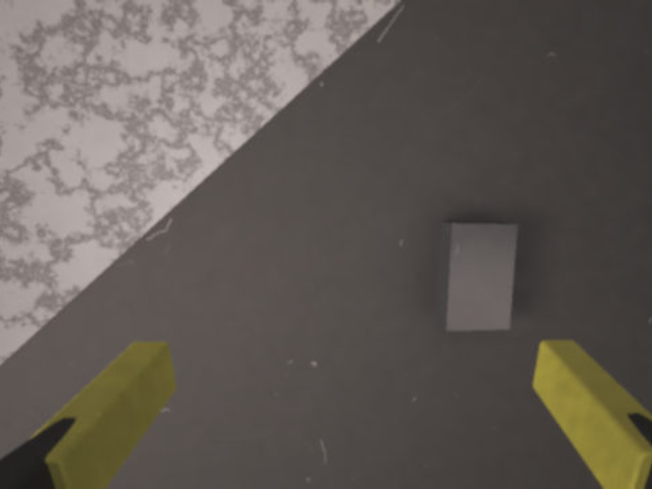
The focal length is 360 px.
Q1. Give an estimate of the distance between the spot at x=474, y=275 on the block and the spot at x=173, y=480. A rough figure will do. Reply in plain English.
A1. Measured point to point, the spot at x=474, y=275 on the block and the spot at x=173, y=480 are 10 inches apart.

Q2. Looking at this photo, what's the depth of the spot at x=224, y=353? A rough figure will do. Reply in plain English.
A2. Relative to the camera, the spot at x=224, y=353 sits at a depth of 10 inches.

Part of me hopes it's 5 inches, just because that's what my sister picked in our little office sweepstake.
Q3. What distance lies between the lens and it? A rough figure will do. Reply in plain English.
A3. The camera sees the spot at x=224, y=353 at a depth of 10 inches.

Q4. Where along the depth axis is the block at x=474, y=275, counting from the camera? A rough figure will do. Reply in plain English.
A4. Along the camera's viewing axis, the block at x=474, y=275 is 9 inches out.

